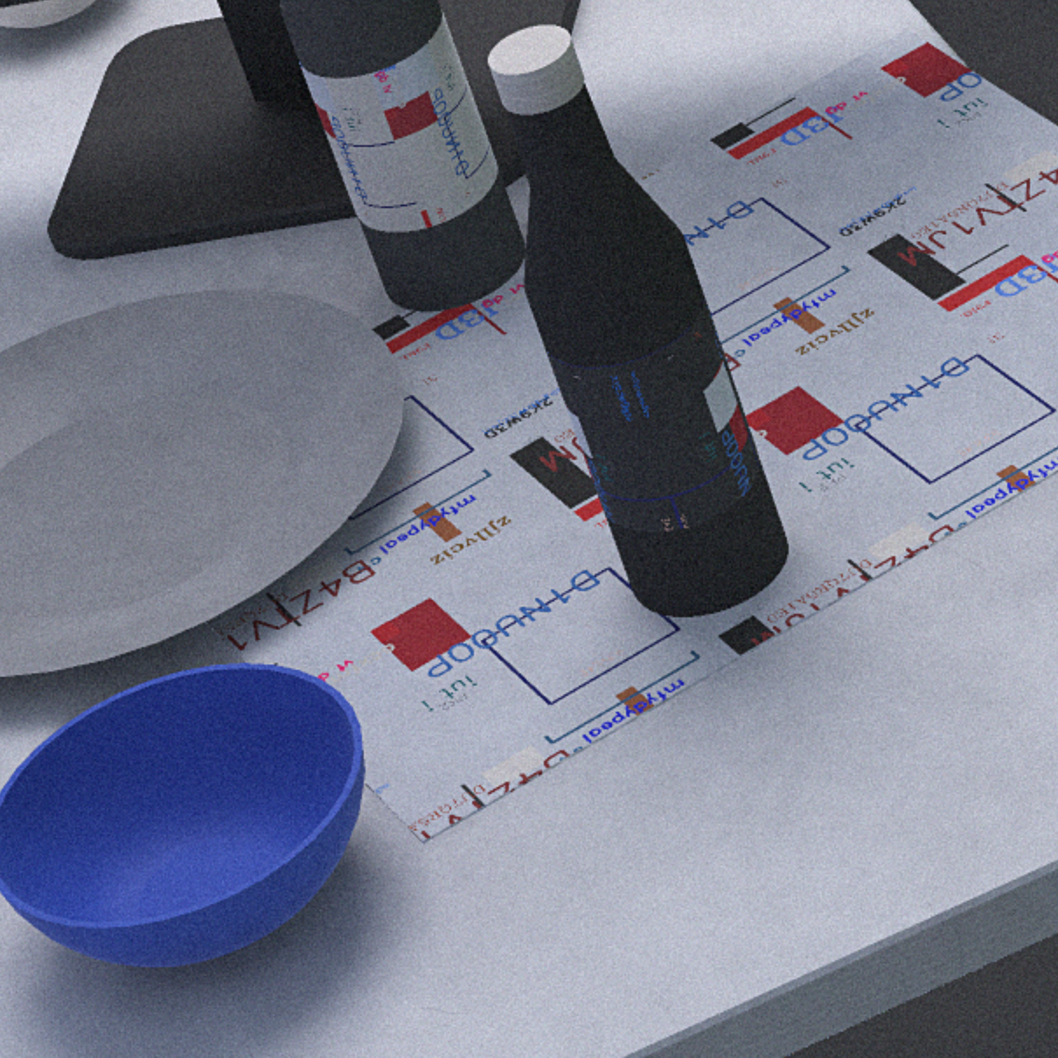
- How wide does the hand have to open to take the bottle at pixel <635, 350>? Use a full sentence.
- The physical width of the bottle at pixel <635, 350> comes out to 6 centimetres.
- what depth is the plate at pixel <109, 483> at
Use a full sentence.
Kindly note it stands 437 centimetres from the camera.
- Measured from the camera, the plate at pixel <109, 483> is 437 centimetres away.
